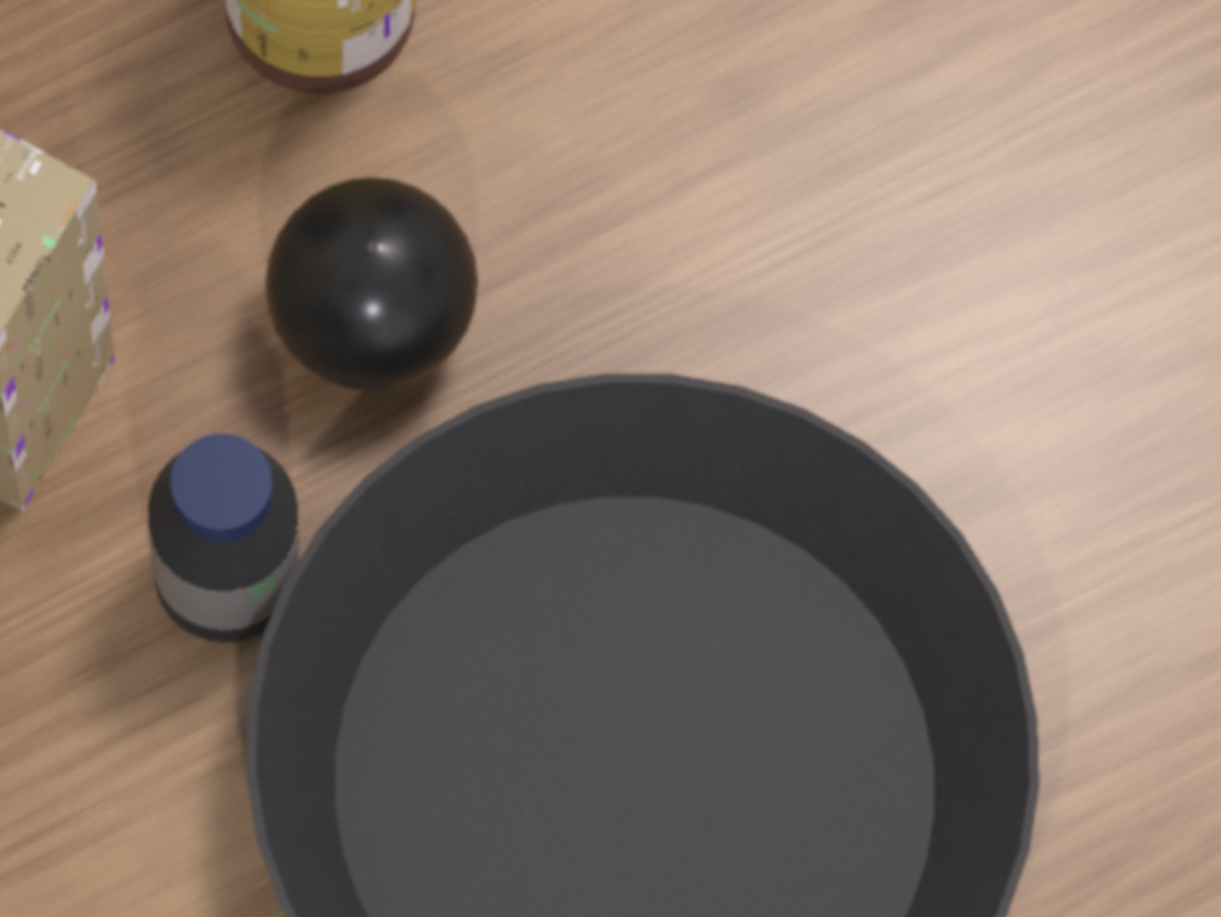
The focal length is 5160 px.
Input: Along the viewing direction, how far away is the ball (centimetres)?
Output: 158 centimeters
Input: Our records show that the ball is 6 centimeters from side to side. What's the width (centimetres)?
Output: 6 centimeters
